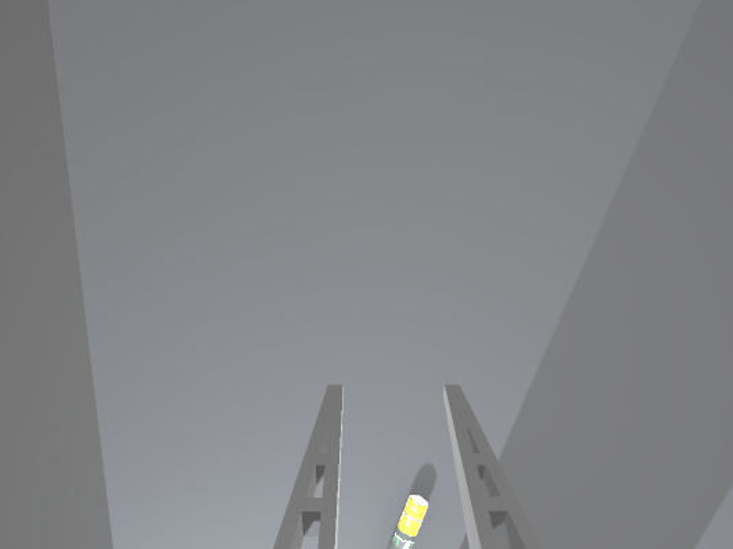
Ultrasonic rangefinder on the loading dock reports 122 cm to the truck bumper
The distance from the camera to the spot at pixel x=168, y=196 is 30 cm.
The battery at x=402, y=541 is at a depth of 25 cm.
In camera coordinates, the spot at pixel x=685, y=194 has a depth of 26 cm.
